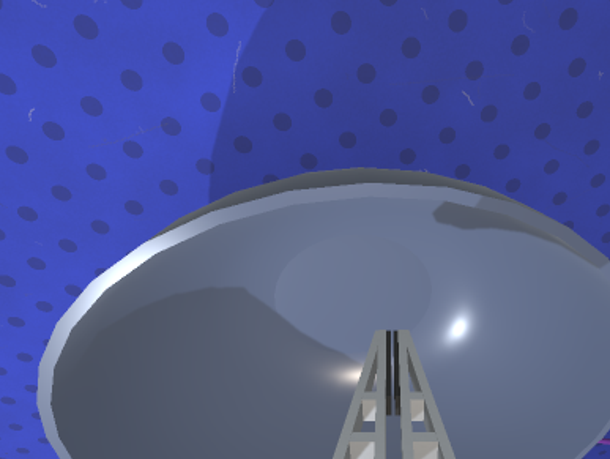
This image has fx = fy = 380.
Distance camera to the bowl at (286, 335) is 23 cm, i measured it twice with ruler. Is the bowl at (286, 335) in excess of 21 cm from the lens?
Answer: yes
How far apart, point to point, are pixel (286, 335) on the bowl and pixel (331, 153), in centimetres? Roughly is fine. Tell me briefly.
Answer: I get 11 cm.
